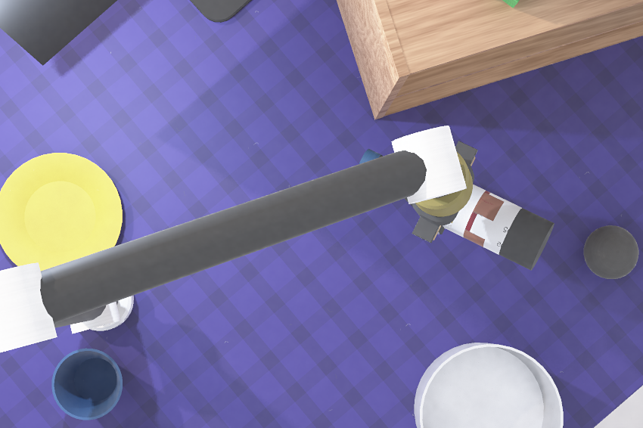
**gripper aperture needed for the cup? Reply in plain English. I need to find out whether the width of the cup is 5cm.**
The true width of the cup is 9cm.

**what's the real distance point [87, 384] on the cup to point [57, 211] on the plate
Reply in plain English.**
Going straight from point [87, 384] on the cup to point [57, 211] on the plate covers 22cm.

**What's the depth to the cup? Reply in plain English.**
The distance from the camera to the cup is 169cm.

